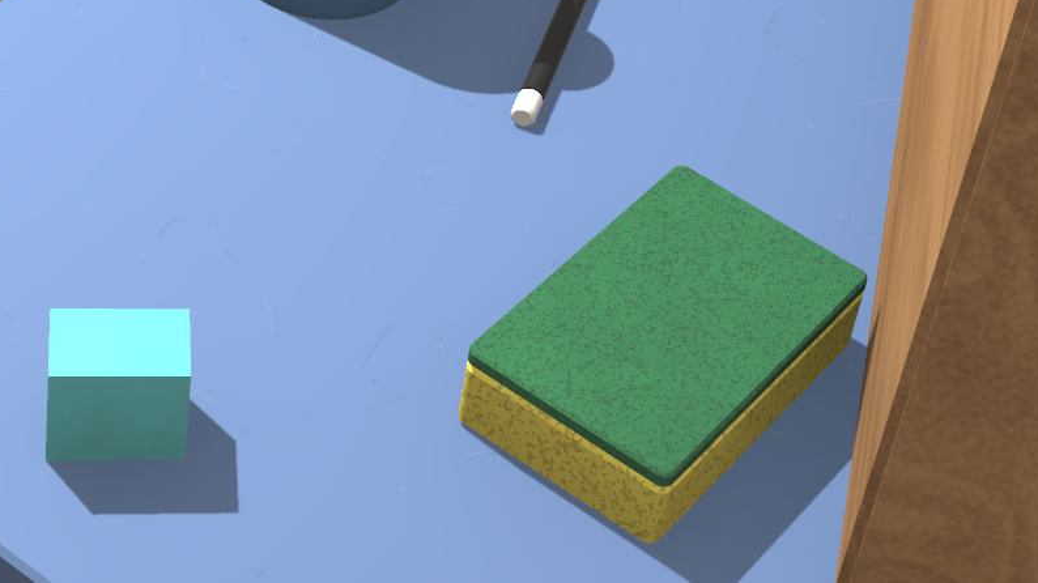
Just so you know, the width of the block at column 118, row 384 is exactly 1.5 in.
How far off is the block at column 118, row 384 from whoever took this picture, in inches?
about 29.7 in
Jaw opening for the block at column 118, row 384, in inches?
1.5 in
